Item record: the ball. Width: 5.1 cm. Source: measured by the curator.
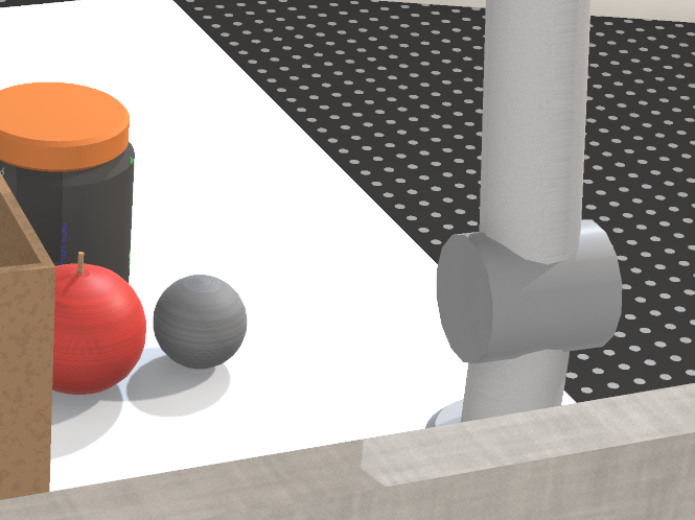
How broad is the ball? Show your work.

Physical size = 5.1 cm (from the question)
There's nothing to calculate: the width is 5.1 cm.
